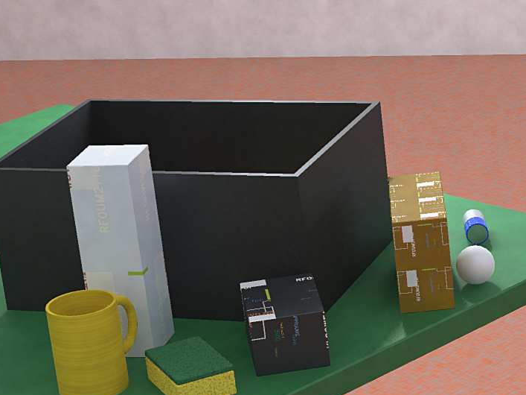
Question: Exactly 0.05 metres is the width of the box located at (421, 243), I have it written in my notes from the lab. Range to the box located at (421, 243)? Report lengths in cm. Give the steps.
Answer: Real span = 5.0 cm (given)
Opposite edges: (393, 245), (447, 239)
Span in pixels = √((447 - 393)² + (245 - 239)²) = 54 px
Focal length ≈ 2160 px
Depth = focal length · real span / span in pixels = 2160 · 5.0 / 54 = 200.0 cm
